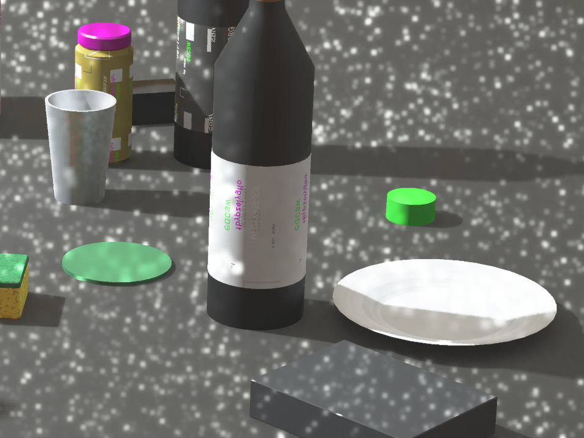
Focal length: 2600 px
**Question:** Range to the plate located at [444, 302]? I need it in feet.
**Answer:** approximately 7.8 feet

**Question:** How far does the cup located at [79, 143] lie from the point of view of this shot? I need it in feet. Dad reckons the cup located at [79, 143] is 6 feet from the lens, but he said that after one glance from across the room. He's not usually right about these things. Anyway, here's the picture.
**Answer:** approximately 8.4 feet

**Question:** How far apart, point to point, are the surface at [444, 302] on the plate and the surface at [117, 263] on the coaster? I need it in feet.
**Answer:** approximately 1 foot

